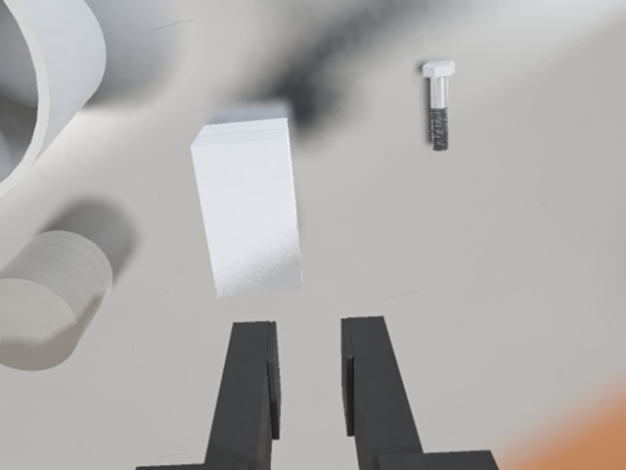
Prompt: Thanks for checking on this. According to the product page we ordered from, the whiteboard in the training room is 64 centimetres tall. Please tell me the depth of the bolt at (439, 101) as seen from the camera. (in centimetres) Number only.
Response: 24.2

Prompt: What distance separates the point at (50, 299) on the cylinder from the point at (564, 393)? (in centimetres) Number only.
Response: 29.4

